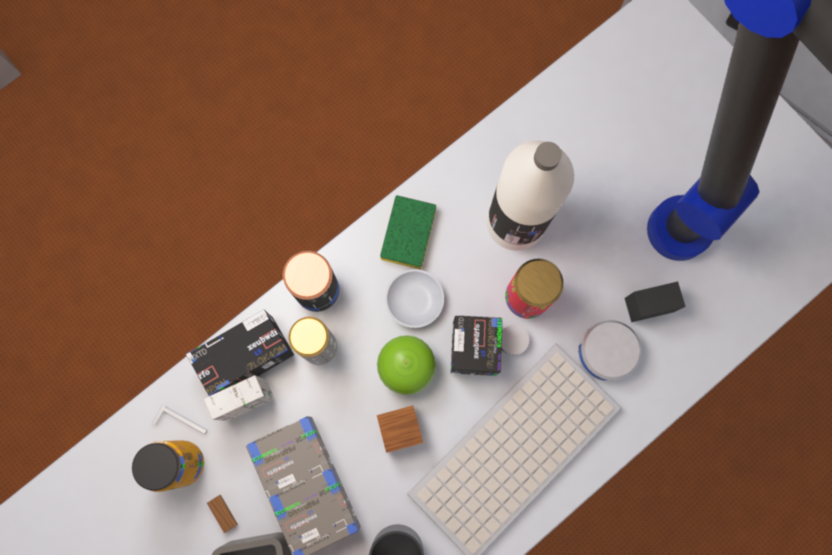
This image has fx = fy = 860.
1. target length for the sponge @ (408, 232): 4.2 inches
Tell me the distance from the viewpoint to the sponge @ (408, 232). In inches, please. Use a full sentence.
The distance between the lens and the sponge @ (408, 232) is 49.1 inches.
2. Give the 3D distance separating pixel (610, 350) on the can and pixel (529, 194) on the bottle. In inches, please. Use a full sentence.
Taking depth into account, pixel (610, 350) on the can and pixel (529, 194) on the bottle are 12 inches apart.
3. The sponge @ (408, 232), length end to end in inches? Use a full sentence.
The overall length of the sponge @ (408, 232) works out to 3.9 inches.
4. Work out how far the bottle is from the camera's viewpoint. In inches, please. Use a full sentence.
The distance from the camera to the bottle is 40.3 inches.
